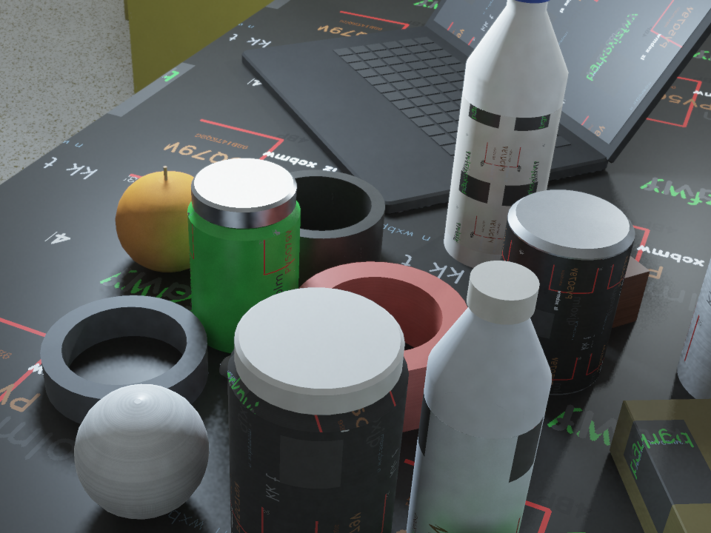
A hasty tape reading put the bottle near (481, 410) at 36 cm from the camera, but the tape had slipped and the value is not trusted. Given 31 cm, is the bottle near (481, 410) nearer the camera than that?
nope
